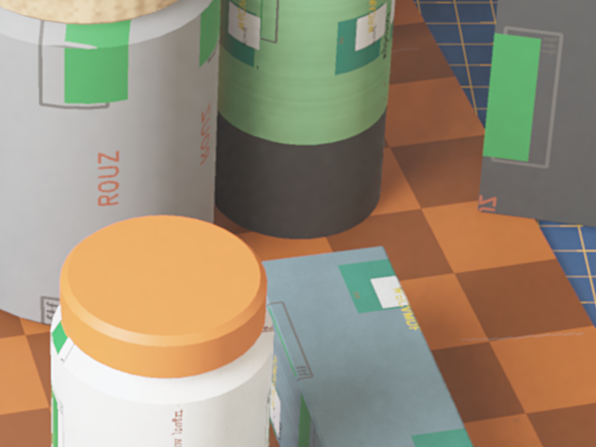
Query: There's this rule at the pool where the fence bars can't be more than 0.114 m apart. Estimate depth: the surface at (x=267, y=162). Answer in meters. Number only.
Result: 1.048
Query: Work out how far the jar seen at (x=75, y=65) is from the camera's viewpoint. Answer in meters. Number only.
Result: 0.952
